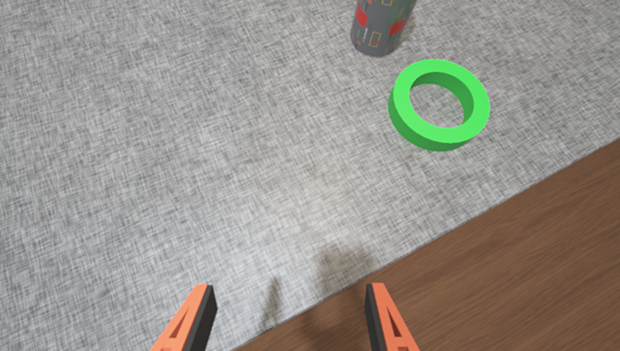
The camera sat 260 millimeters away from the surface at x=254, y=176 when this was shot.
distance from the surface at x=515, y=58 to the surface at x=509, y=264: 584 millimeters
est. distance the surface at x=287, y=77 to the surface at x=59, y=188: 211 millimeters
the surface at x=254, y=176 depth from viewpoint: 260 millimeters
